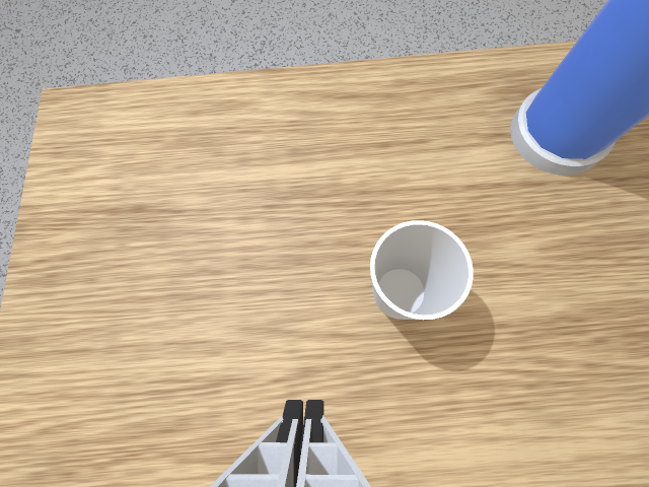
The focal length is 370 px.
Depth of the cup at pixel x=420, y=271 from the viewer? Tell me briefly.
Relative to the camera, the cup at pixel x=420, y=271 sits at a depth of 315 mm.
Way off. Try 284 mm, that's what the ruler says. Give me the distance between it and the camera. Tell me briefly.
The distance from the camera to the cup at pixel x=420, y=271 is 284 mm.
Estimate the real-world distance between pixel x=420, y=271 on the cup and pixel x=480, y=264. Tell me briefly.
Measured point to point, pixel x=420, y=271 on the cup and pixel x=480, y=264 are 54 mm apart.
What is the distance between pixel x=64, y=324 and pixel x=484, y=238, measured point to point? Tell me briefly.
In the real scene, pixel x=64, y=324 and pixel x=484, y=238 are separated by 346 mm, point to point.
